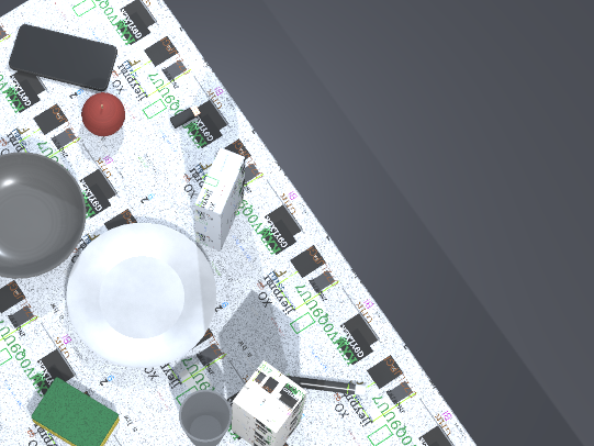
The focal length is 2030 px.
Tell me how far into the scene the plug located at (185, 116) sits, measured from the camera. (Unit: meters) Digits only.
2.94
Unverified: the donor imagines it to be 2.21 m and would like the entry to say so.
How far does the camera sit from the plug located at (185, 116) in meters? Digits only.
2.94
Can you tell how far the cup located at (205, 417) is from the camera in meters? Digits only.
2.82
